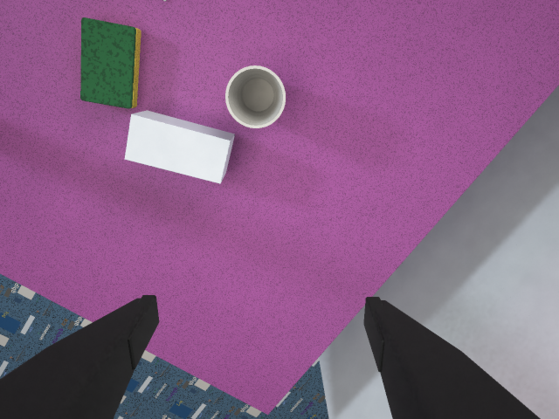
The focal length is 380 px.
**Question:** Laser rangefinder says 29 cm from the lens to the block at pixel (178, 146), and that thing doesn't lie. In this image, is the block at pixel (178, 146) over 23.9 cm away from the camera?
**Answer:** Yes

